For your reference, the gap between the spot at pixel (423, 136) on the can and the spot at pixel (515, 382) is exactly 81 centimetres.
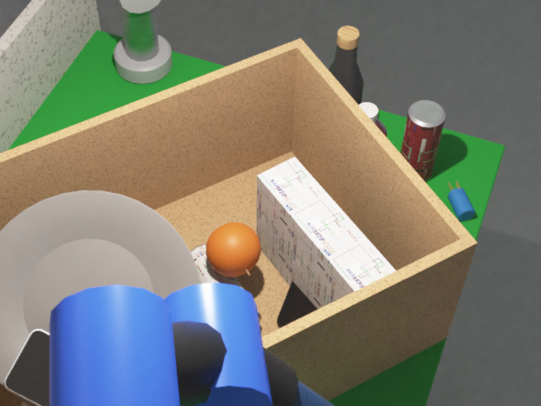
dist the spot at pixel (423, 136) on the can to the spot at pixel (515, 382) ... 81 centimetres
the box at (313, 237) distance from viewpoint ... 111.2 centimetres
